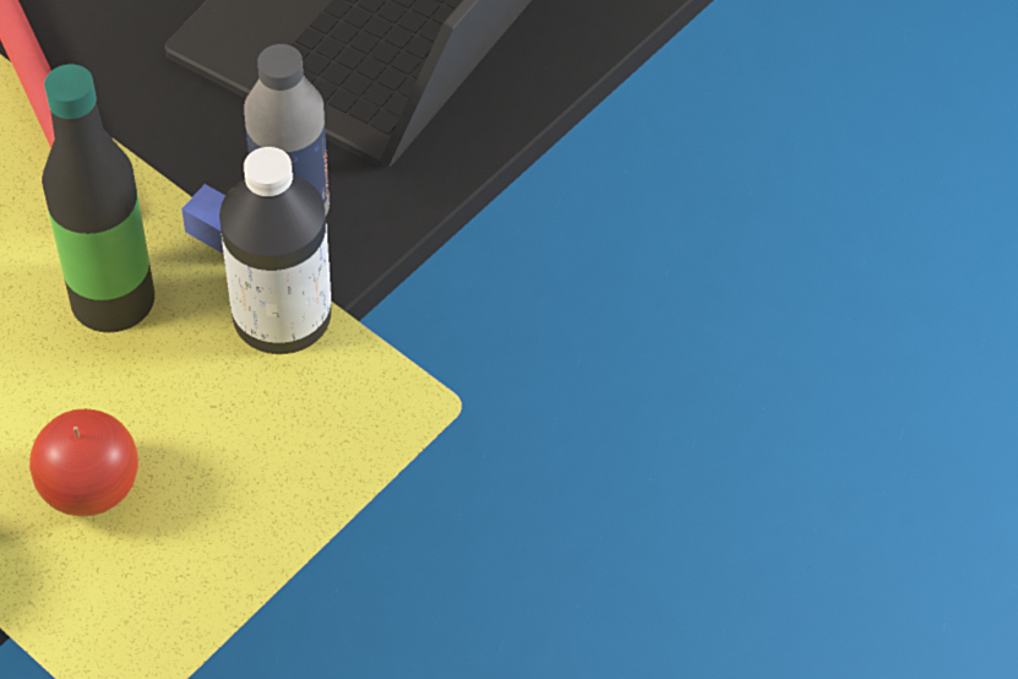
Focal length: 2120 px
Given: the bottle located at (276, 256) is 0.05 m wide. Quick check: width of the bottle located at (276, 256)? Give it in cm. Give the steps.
True span ≈ 5.0 cm (as stated)
So the width is 5.0 cm.
